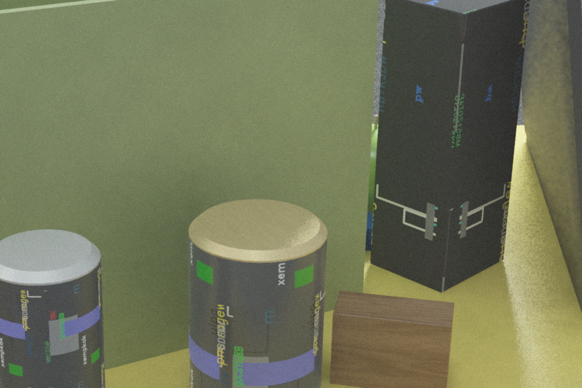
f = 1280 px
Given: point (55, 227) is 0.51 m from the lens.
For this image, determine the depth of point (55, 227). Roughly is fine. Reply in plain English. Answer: The z-distance from the camera to point (55, 227) is 0.51 m.
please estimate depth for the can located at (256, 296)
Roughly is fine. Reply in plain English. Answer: The z-distance from the camera to the can located at (256, 296) is 0.48 m.
